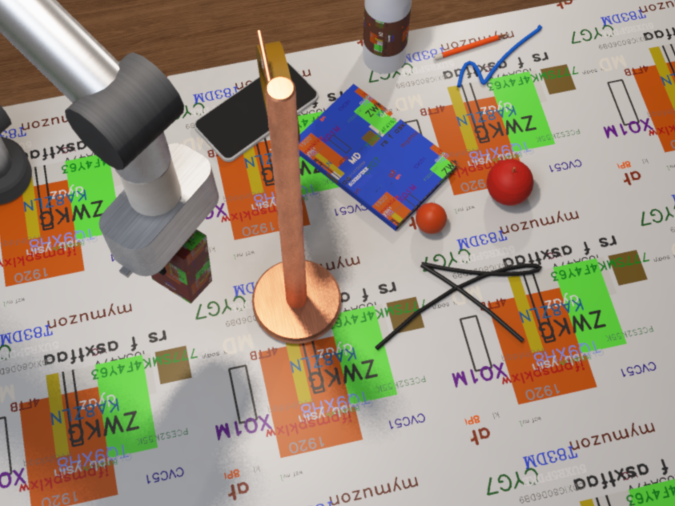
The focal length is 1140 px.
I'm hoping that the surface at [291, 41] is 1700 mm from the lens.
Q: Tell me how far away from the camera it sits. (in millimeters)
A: 2316 mm
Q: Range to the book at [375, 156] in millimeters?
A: 1483 mm
